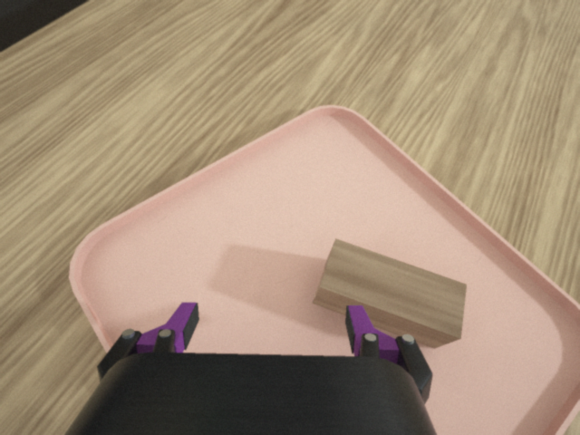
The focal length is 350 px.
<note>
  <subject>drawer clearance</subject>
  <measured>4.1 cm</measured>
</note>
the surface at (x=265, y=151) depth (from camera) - 27 cm.
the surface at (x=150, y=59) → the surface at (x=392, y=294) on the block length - 28 cm.
